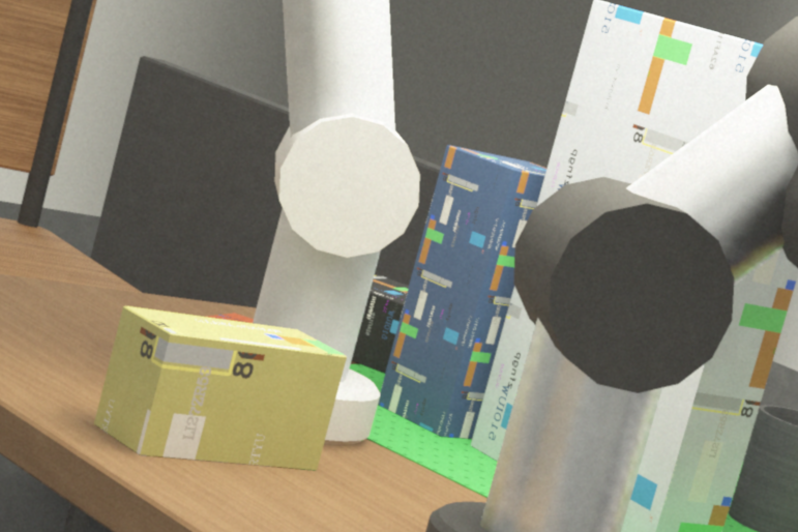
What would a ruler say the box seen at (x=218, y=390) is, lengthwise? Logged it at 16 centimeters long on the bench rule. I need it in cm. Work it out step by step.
Physical size ≈ 16.0 cm (as stated)
There's nothing to calculate: the length is 16.0 cm.
